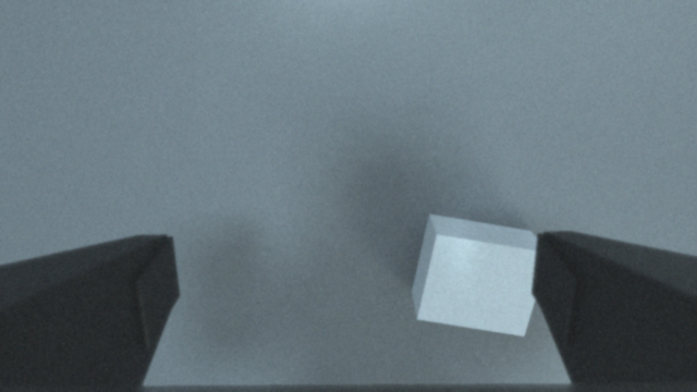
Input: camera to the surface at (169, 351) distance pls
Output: 227 mm.
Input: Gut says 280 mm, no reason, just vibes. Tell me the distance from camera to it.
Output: Around 227 mm.
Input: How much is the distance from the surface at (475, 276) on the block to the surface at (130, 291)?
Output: Around 130 mm.
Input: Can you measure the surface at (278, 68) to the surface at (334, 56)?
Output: About 20 mm, straight-line.
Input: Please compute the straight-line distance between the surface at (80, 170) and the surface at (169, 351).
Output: It comes to 80 mm.
